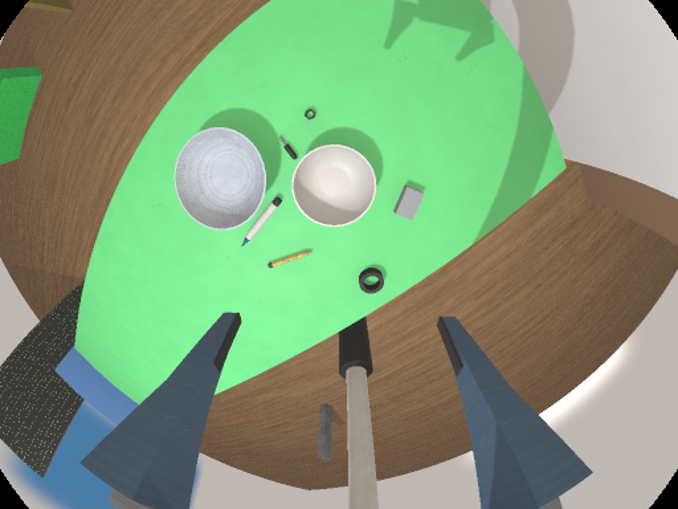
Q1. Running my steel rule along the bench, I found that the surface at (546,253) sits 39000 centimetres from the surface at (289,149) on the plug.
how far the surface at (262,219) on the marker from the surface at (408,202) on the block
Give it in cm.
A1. 25.4 centimetres

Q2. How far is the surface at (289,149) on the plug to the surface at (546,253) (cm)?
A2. That 39000 centimetres doesn't fit this picture. I'd estimate 159.8 centimetres.

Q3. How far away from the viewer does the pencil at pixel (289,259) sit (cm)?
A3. 46.4 centimetres

